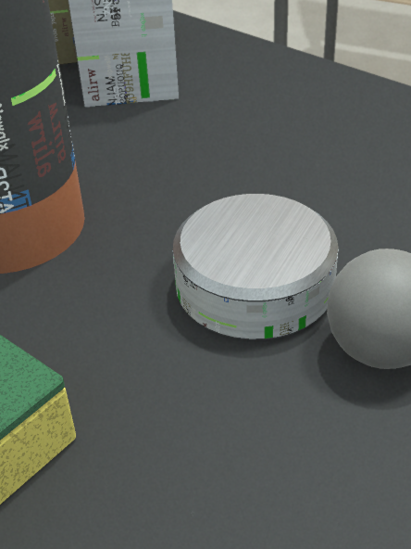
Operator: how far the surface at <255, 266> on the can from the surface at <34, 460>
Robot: About 5.4 inches apart.
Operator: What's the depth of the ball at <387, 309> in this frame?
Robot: About 14.1 inches.
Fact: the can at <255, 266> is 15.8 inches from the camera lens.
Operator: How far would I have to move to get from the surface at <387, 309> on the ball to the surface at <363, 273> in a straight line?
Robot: 0.8 inches
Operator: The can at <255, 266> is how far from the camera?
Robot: It's 15.8 inches, as stated.
